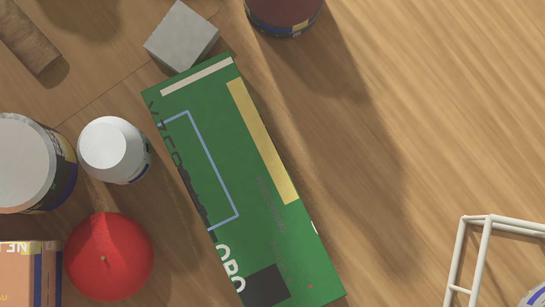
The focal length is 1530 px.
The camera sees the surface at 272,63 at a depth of 112.5 cm.
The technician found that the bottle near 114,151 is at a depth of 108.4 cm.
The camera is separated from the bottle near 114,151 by 108.4 cm.
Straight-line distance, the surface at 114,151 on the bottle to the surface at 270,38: 20.6 cm.
